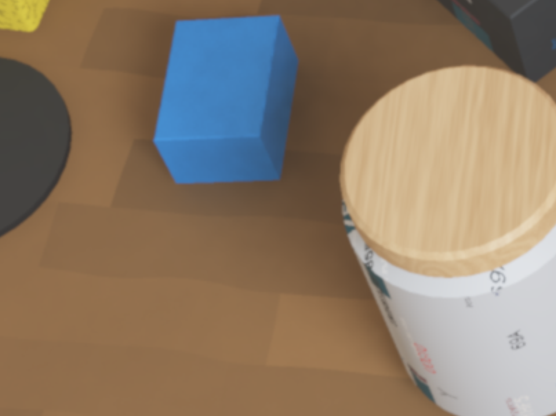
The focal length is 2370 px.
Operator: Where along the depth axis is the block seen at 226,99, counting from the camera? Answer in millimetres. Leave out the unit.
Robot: 940
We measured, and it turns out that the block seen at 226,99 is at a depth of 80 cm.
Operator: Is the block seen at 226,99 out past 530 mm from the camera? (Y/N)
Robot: Y
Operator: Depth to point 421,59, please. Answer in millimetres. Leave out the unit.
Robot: 823
